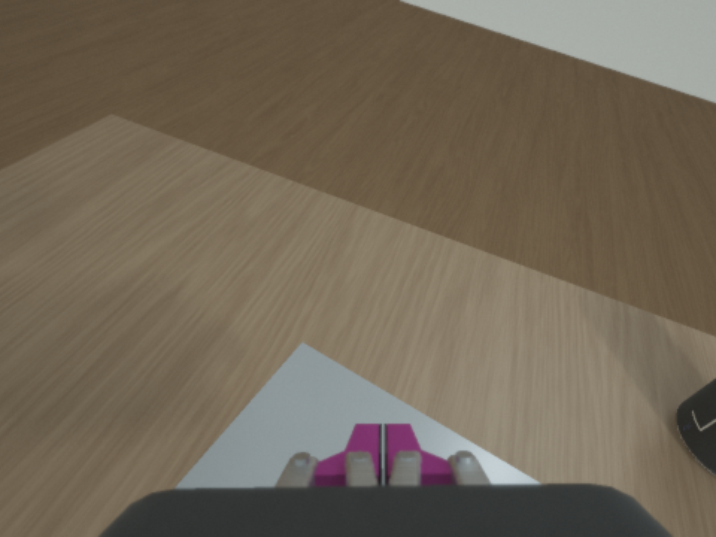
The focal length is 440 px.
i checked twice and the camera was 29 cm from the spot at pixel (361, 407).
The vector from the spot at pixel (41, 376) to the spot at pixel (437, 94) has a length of 280 cm.
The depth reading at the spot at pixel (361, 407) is 29 cm.
